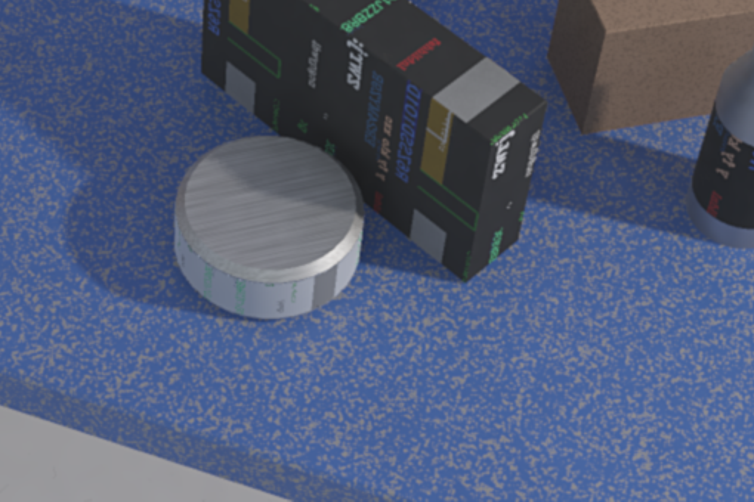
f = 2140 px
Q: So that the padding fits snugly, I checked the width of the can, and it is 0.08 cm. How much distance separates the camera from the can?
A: 0.95 meters.
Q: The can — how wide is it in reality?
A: I think there's been a mix-up: it looks like 0.08 meters, not 0.08 cm.
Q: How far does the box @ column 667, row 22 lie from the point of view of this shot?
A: 1 meter.
